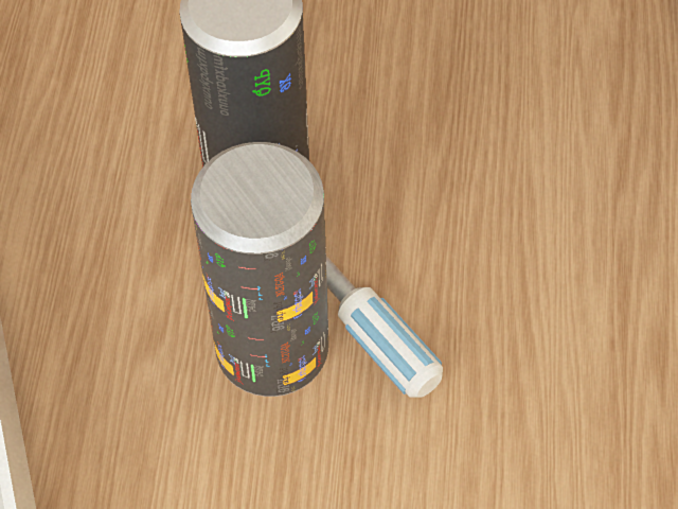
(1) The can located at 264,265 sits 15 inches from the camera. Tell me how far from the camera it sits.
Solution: It's 15 inches away.
